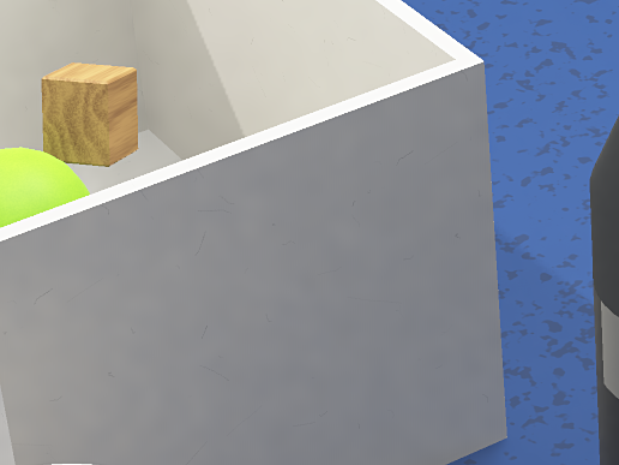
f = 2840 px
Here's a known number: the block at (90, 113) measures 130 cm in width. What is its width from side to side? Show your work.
130 cm can't be right, so I'll go by the picture.
Distance ≈ 114.5 cm
Opposite edges: (42, 114), (137, 114)
Size in the image = 137 − 42 = 95 px
Physical size = distance × size in the image ÷ focal length = 114.5 × 95 ÷ 2840 = 3.8 cm
